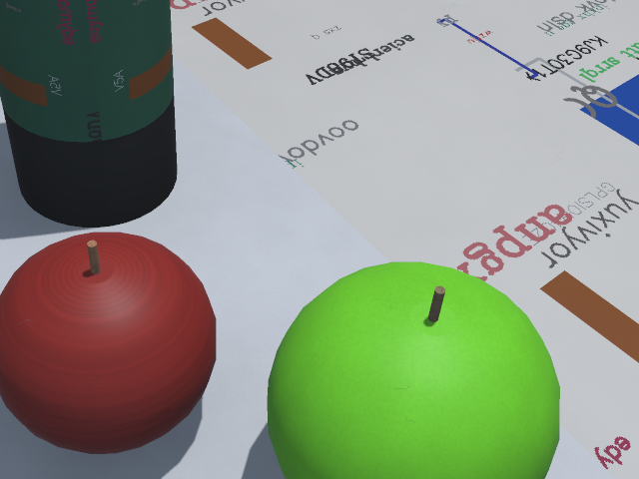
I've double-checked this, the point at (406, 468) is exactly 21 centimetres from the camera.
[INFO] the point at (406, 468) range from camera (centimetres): 21
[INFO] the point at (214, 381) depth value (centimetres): 29
